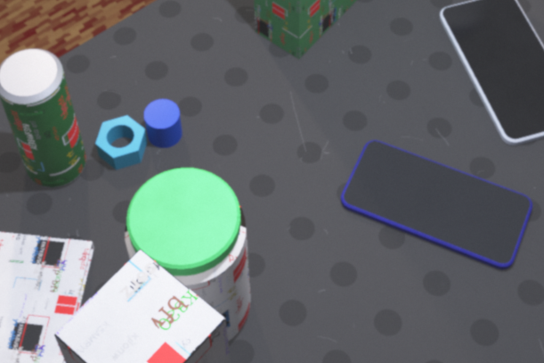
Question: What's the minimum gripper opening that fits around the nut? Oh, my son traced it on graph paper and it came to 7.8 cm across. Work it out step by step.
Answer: True size ≈ 7.8 cm (given)
Answer: 7.8 cm
